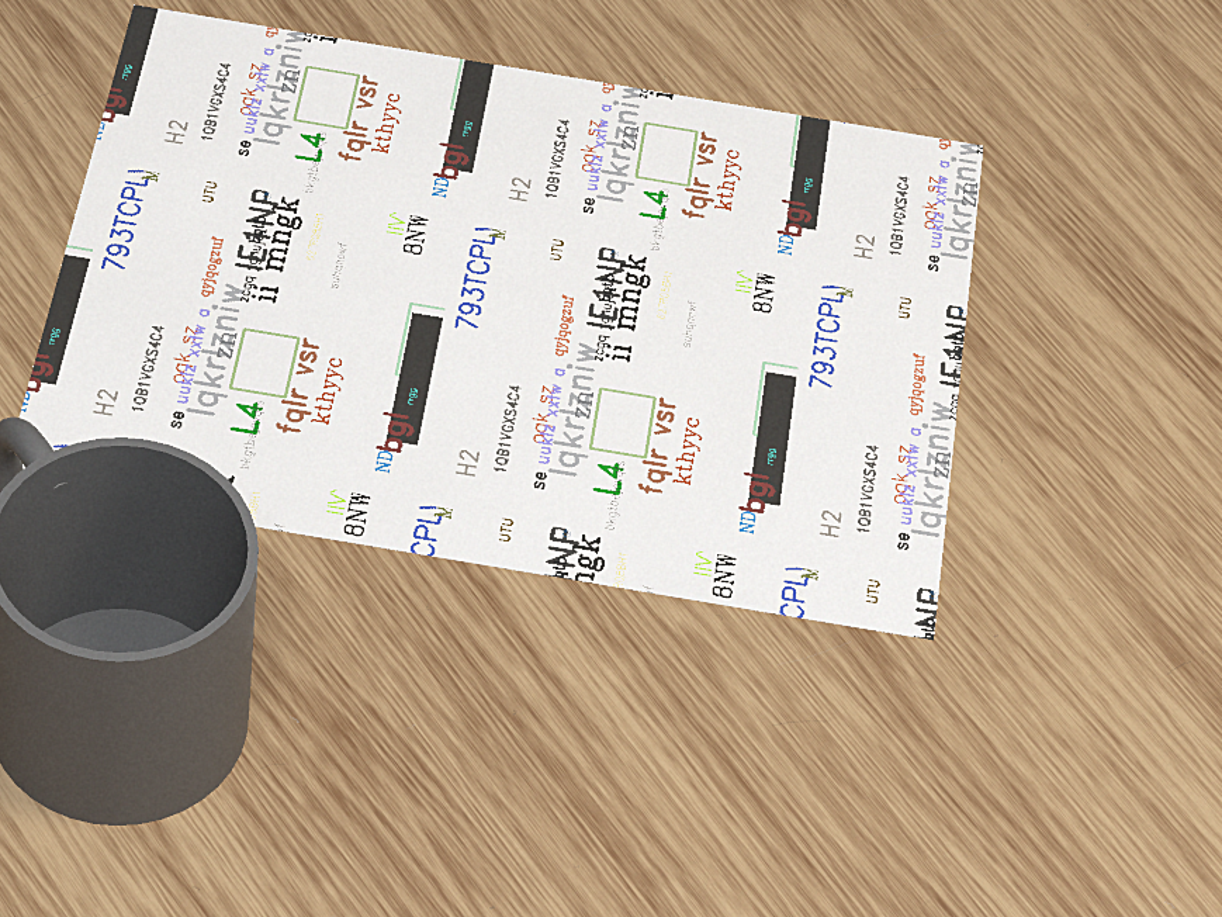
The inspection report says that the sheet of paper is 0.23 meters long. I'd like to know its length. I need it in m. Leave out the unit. 0.23
